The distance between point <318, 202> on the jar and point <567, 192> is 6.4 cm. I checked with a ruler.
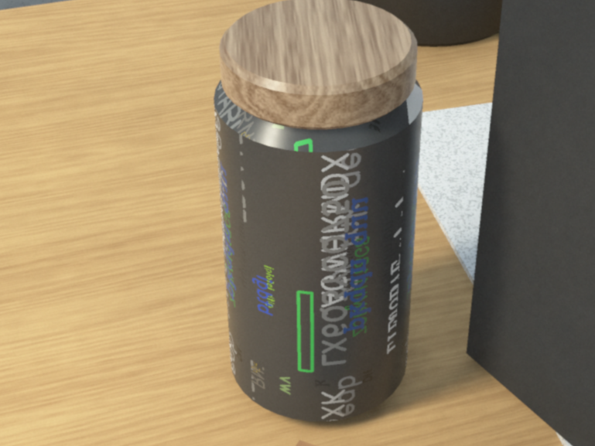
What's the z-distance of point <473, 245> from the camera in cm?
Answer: 41.2 cm
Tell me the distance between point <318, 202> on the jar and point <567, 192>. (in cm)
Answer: 6.4 cm
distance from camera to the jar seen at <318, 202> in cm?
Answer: 29.4 cm
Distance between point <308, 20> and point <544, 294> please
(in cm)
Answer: 9.9 cm
